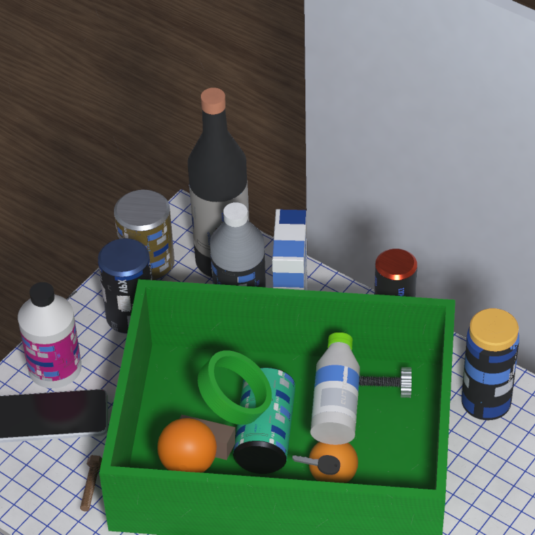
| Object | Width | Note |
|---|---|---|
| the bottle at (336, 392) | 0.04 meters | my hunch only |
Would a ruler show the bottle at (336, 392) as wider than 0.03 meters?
yes
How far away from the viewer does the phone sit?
around 2.33 meters
